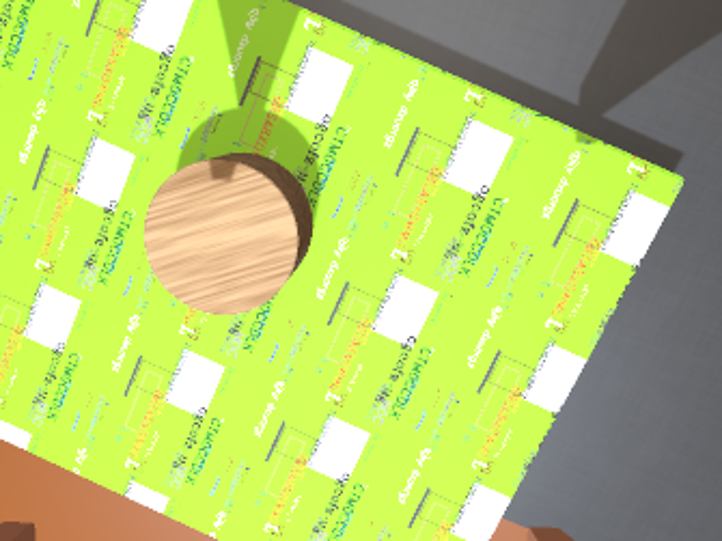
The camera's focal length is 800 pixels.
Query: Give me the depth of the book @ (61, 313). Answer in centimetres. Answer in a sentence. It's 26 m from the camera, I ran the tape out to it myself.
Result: I think there's been a mix-up: it looks like 25.8 centimetres, not 26 m.
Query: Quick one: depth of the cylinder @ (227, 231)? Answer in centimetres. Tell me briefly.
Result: Close to 21.8 centimetres.
